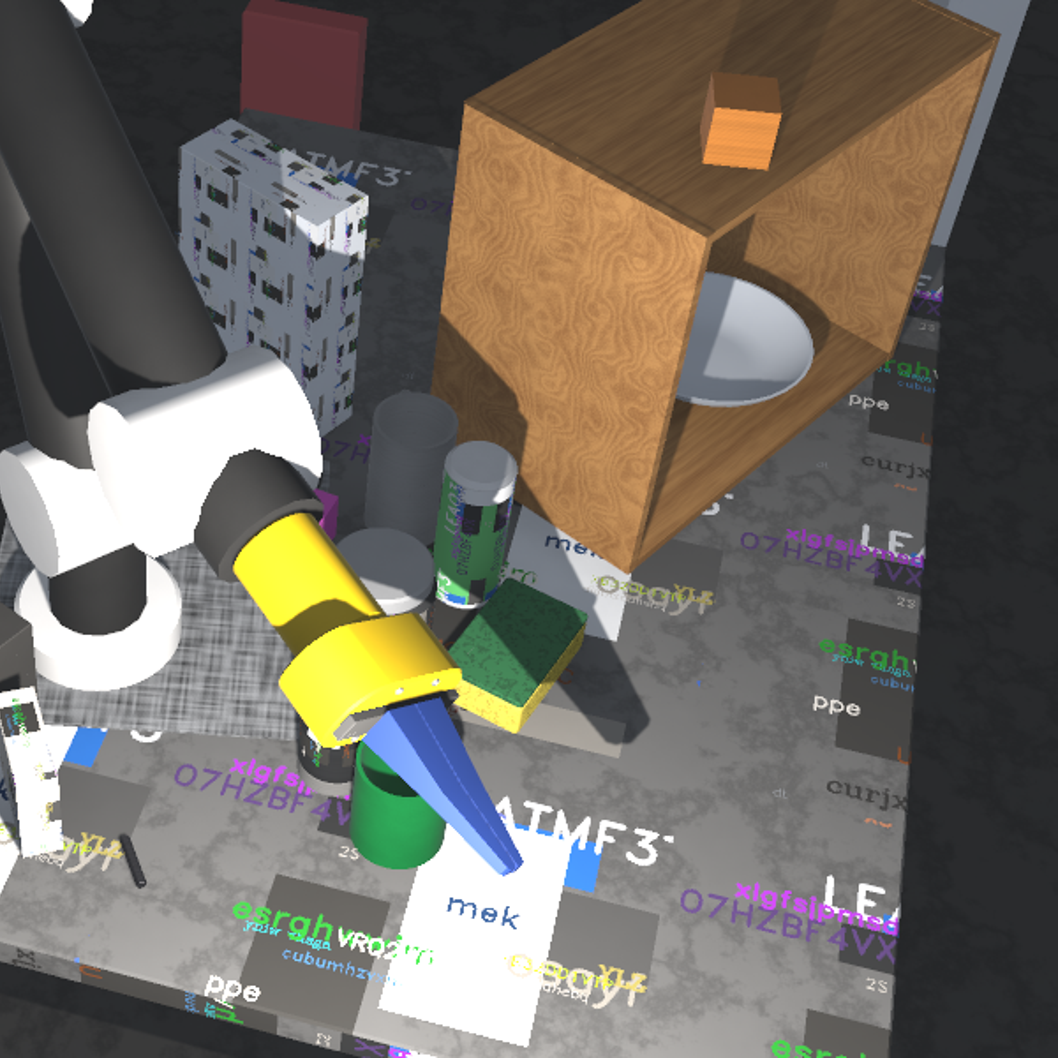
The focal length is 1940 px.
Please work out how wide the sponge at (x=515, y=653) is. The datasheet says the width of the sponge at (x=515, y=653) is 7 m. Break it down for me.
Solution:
7 m can't be right, so I'll go by the picture.
Depth ~ 141.5 cm
Edge pixels: (471, 622), (552, 681)
Span in the image = sqrt((552 - 471)**2 + (681 - 622)**2) = 100 px
Real span = depth * span in the image / focal length = 141.5 * 100 / 1940 = 7.3 cm
